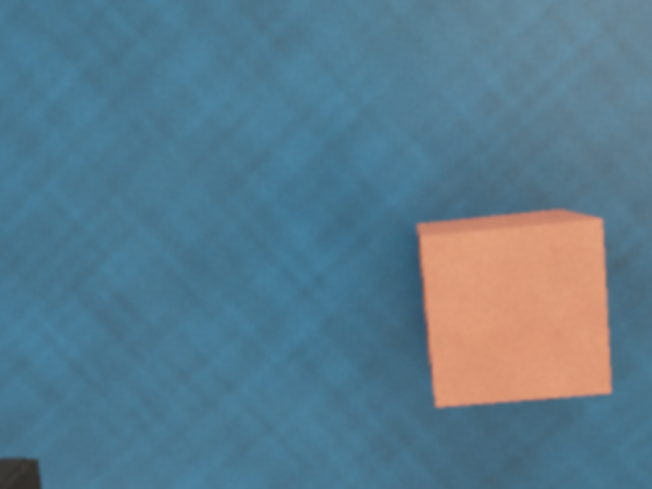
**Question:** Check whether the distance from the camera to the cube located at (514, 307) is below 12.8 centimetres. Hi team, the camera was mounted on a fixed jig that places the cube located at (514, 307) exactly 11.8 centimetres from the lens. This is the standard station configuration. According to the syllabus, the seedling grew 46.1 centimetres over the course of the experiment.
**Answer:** yes

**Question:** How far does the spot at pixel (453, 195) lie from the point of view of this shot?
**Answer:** 14.7 centimetres

